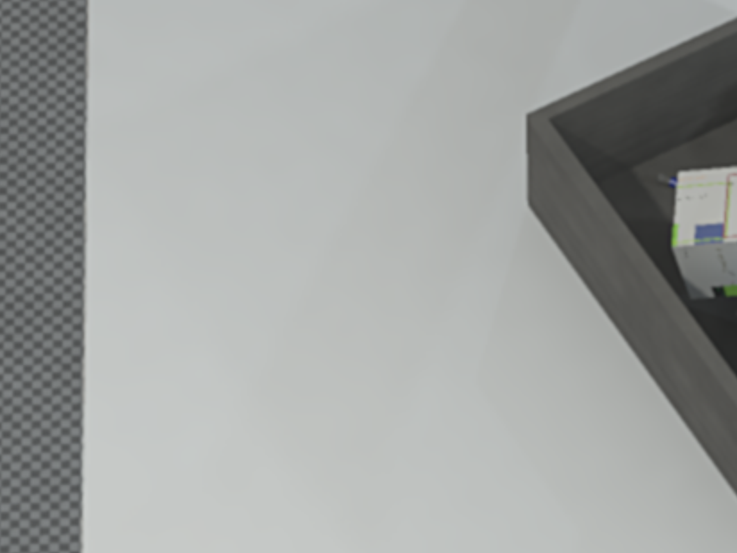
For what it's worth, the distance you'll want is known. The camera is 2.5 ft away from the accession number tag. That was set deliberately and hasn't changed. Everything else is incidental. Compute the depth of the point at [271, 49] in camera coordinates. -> 14.9 ft
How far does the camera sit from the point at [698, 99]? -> 14.5 ft
